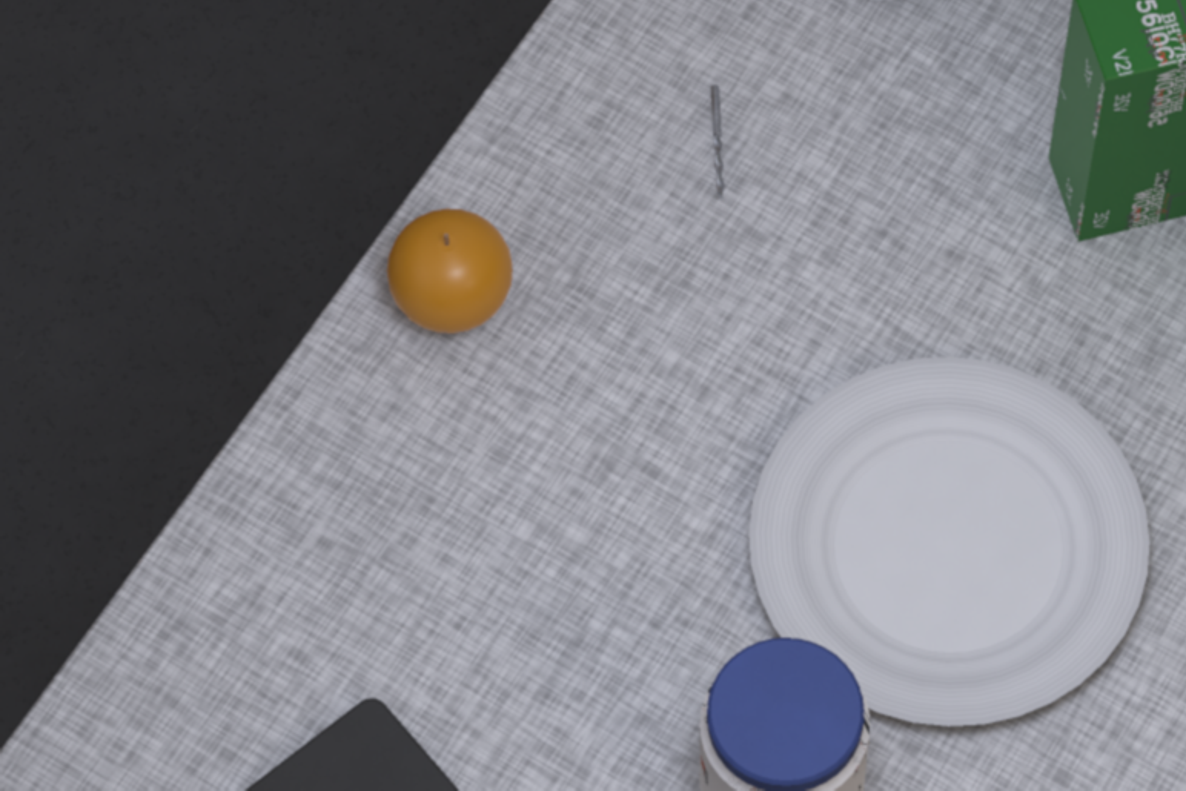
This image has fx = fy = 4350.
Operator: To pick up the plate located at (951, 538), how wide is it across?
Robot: Measured across, the plate located at (951, 538) comes to 0.22 m.
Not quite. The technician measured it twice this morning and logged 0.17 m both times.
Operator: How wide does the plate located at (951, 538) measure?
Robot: Width-wise, the plate located at (951, 538) comes in at 0.17 m.
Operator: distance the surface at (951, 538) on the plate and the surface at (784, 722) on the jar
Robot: The Euclidean distance from the surface at (951, 538) on the plate to the surface at (784, 722) on the jar measures 0.16 m.
